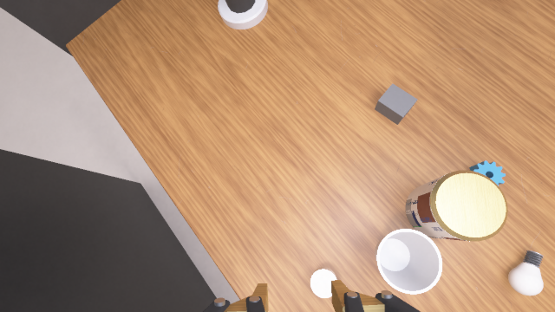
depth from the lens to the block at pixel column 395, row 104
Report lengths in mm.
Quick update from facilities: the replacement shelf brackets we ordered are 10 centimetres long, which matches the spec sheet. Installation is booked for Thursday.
417 millimetres
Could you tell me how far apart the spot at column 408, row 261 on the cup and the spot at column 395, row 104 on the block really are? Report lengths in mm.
218 millimetres
